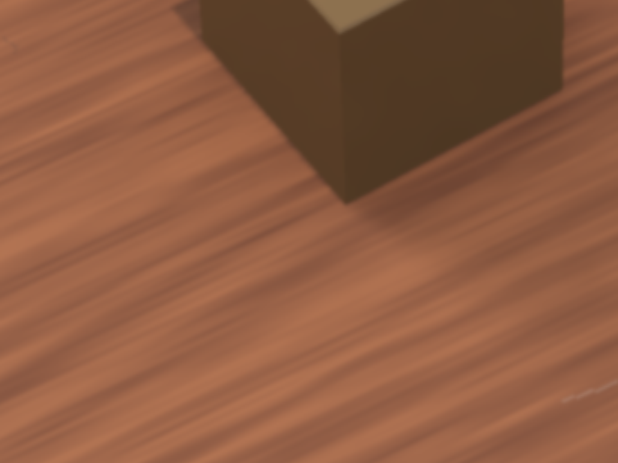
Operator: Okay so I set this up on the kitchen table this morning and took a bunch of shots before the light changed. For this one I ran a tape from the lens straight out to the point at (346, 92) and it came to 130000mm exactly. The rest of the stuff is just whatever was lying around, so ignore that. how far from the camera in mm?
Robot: It looks closer to 1072mm, so I'd double-check that 130000mm.
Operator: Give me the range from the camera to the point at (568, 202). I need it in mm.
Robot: 1099mm.
